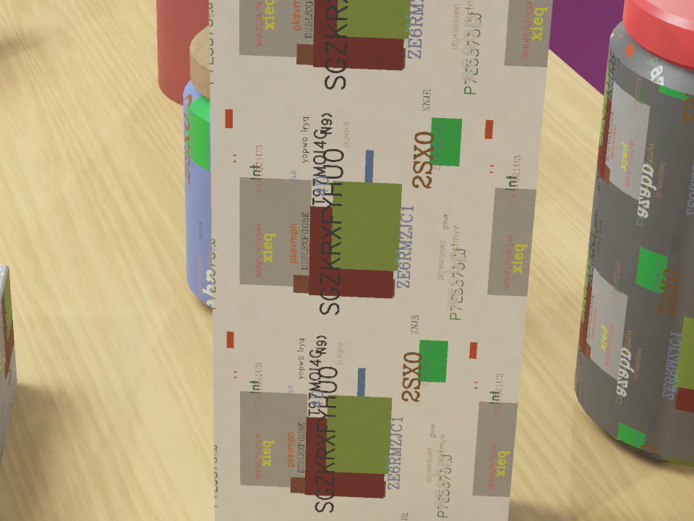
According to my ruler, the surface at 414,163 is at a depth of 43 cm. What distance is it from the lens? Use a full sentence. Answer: The surface at 414,163 is at a depth of 43 cm.
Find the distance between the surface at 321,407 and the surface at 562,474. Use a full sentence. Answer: As the crow flies, the surface at 321,407 to the surface at 562,474 is 9.3 cm.
